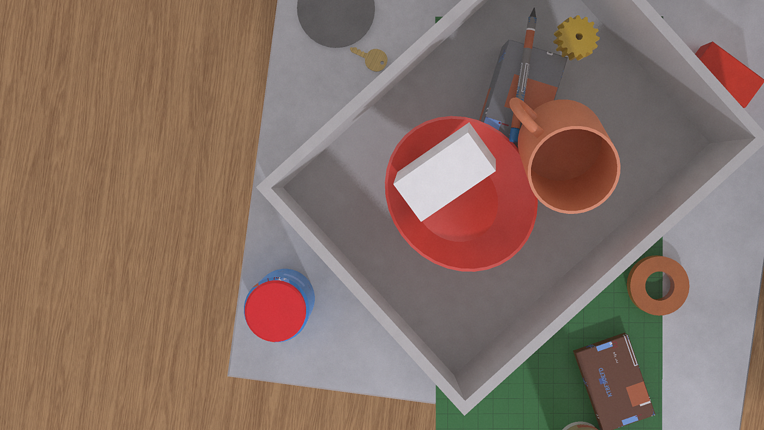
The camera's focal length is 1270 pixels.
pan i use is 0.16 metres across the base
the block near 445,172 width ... 0.05 metres
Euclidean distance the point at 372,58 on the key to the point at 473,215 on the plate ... 0.22 metres
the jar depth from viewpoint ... 1.25 metres
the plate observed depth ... 1.3 metres
